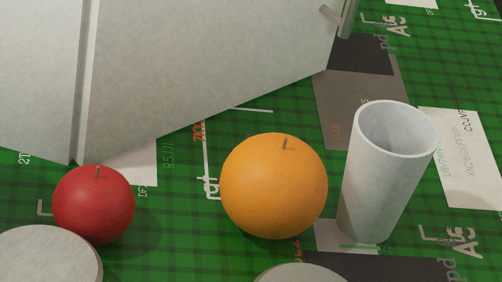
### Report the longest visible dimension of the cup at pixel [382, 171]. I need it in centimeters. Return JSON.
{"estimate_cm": 11.4}

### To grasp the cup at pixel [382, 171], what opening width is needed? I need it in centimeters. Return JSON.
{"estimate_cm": 5.8}

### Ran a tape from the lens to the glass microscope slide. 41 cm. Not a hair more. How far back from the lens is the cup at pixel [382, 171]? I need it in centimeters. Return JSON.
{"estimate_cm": 78.3}

